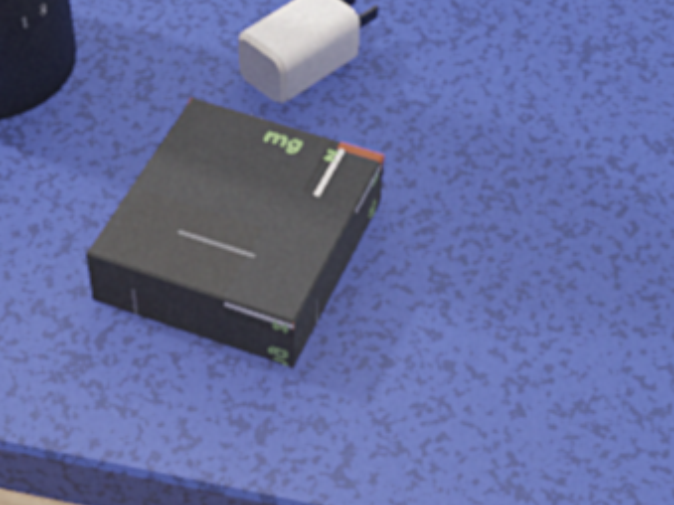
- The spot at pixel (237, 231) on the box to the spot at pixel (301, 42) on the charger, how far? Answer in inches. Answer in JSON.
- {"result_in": 4}
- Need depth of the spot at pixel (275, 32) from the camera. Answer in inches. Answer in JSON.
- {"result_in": 23}
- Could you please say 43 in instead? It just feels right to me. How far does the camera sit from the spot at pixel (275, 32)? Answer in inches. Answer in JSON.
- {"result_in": 23}
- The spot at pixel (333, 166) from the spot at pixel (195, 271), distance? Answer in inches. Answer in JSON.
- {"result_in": 2.7}
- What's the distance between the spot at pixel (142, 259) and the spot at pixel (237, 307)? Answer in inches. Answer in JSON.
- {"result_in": 1.5}
